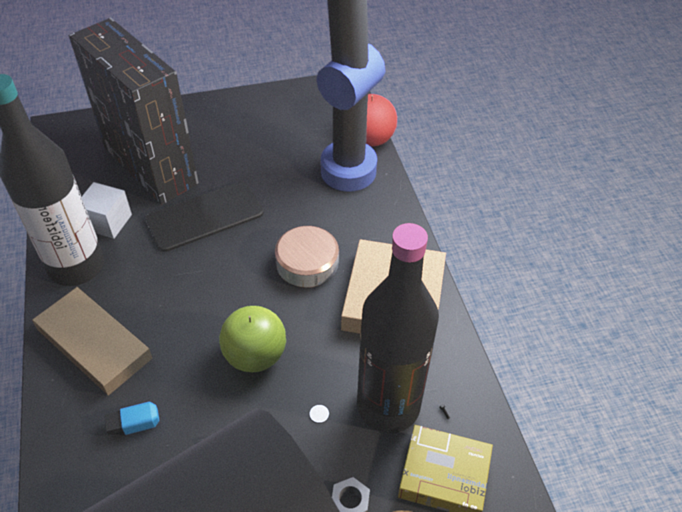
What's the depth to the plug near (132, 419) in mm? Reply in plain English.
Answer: The distance between the lens and the plug near (132, 419) is 818 mm.
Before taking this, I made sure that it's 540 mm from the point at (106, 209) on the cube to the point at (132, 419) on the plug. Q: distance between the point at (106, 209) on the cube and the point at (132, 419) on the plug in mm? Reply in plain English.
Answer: Going straight from the point at (106, 209) on the cube to the point at (132, 419) on the plug covers 540 mm.
